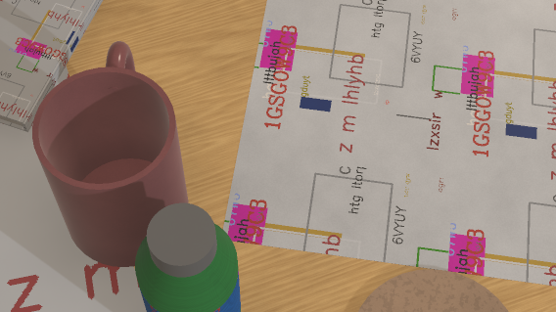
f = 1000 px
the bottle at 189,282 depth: 17.4 inches
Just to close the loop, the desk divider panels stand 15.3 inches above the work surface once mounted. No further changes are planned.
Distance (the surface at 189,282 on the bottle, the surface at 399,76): 8.7 inches
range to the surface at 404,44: 24.1 inches
